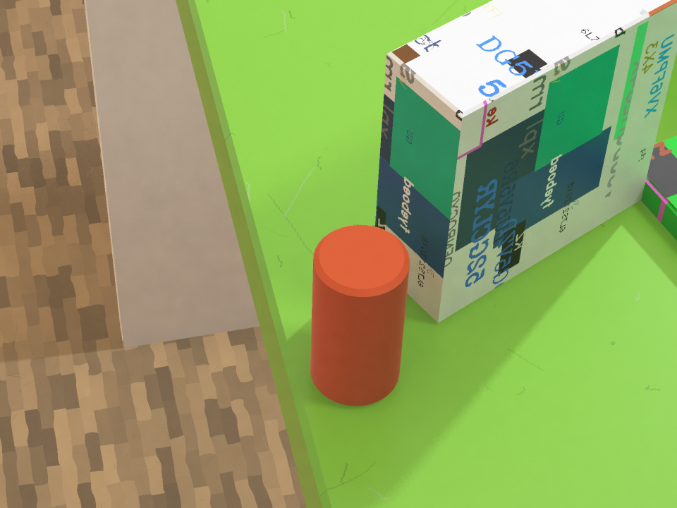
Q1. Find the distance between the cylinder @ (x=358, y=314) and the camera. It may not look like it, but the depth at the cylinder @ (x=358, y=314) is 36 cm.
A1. 36 cm

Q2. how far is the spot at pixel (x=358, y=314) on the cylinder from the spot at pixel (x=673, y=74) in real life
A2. 16 cm

